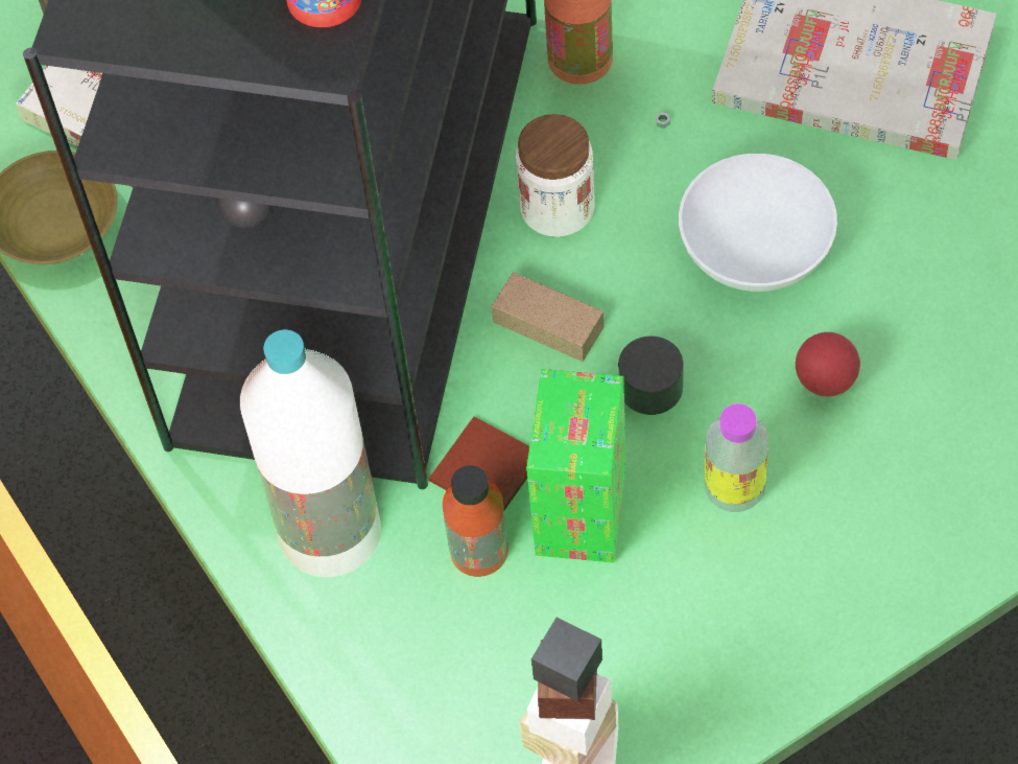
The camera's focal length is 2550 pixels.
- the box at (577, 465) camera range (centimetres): 203
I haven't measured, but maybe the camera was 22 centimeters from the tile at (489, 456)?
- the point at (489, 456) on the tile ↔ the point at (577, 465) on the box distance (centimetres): 20
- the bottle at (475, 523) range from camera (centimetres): 208
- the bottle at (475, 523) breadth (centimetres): 5
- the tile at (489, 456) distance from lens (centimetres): 222
